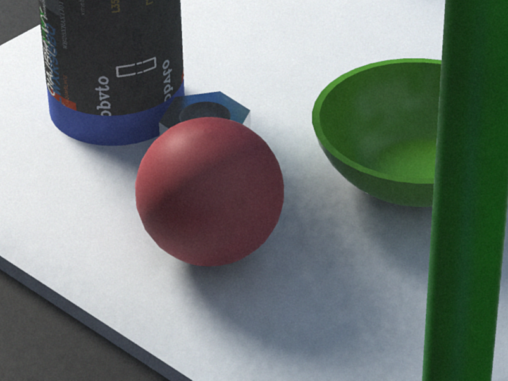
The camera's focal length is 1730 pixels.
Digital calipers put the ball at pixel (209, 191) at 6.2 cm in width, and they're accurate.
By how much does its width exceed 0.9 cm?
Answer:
5.3 cm
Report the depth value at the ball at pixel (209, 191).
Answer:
about 70.8 cm
